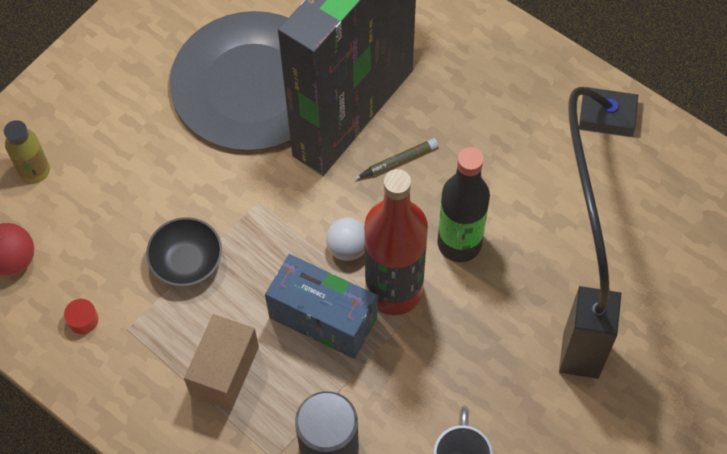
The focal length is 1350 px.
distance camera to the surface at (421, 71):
192 centimeters
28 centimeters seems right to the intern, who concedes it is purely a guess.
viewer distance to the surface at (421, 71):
192 centimeters
